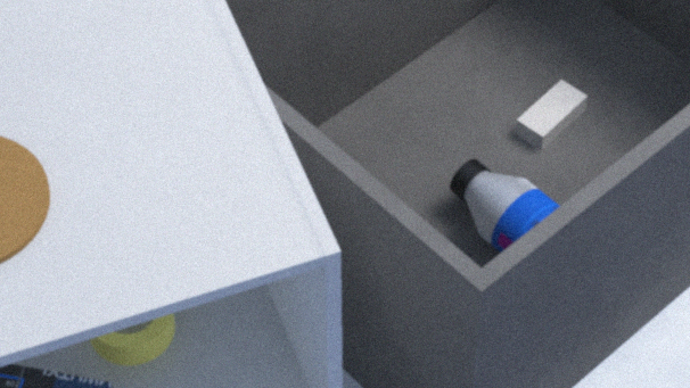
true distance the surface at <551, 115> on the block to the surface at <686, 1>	13.8 centimetres
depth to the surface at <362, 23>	128.9 centimetres
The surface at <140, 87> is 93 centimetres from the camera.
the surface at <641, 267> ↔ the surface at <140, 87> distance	40.7 centimetres
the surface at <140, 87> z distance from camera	93 centimetres
